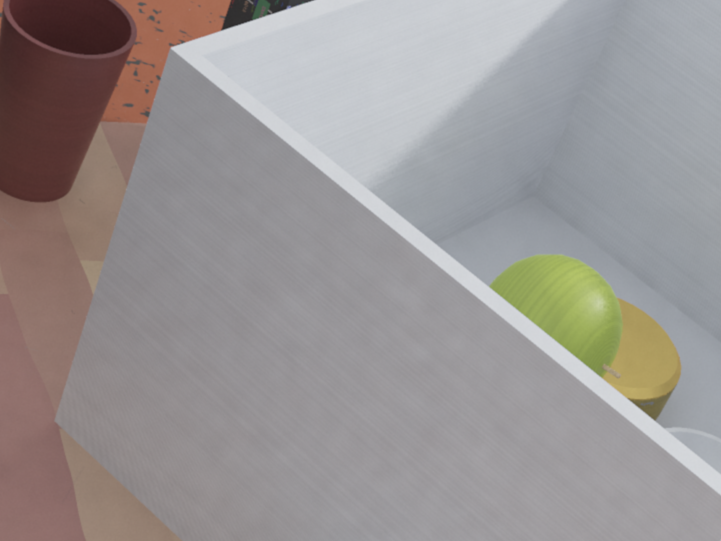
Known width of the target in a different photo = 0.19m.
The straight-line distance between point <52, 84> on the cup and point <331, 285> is 0.274m.
